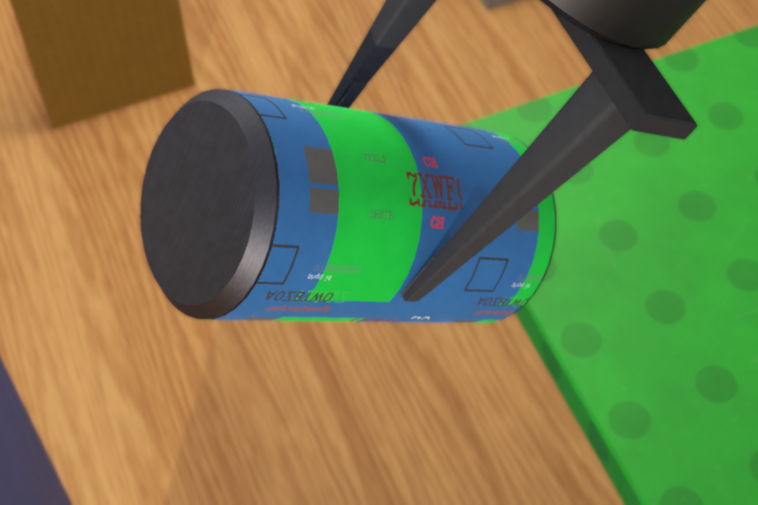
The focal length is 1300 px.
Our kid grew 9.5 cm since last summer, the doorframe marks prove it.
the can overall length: 13.2 cm
